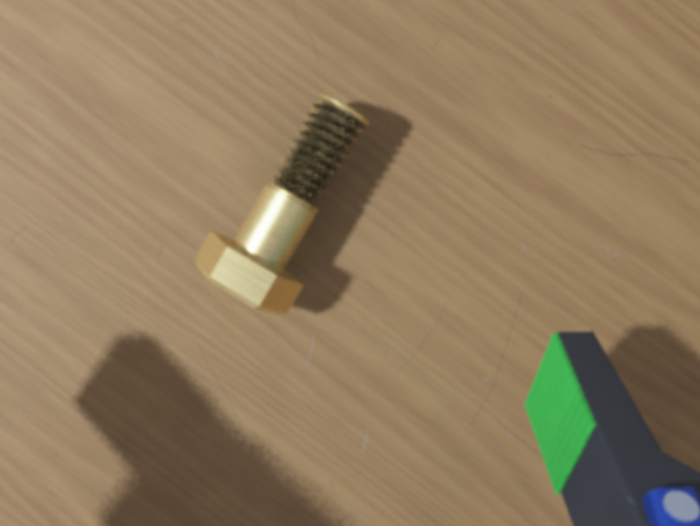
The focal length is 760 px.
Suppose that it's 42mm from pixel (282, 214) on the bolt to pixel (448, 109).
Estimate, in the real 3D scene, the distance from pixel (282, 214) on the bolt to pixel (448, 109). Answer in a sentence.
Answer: It comes to 42mm.
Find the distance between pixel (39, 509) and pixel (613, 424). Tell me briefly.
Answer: Straight line: 121mm.
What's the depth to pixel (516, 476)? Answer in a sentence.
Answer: The camera is 165mm from pixel (516, 476).
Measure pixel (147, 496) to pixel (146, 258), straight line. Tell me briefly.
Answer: 53mm
